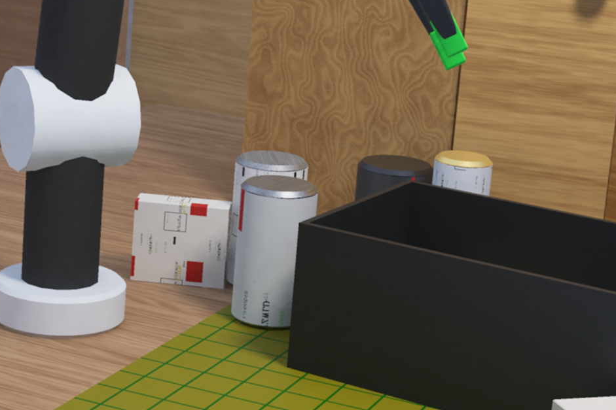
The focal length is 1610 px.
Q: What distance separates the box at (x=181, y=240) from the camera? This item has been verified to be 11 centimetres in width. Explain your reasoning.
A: Physical span = 11.0 cm (your figure)
Edges: (133, 236), (228, 245)
Apparent span = sqrt((228 - 133)**2 + (245 - 236)**2) = 95 px
Distance from the camera = focal length * physical span / apparent span = 1610 * 11.0 / 95 = 186.4 cm
